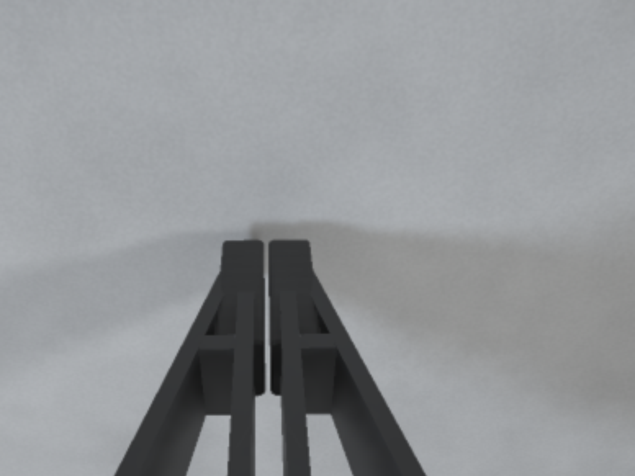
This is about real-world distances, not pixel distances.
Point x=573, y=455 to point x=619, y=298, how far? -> Around 0.063 m
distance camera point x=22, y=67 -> Around 0.09 m
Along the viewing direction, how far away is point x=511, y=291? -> Around 0.132 m
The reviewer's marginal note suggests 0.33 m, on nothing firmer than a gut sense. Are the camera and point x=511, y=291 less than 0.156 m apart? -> Yes
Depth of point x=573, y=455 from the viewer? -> Around 0.176 m
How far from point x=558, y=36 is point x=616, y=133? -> Around 0.023 m
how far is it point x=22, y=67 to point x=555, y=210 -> Around 0.1 m
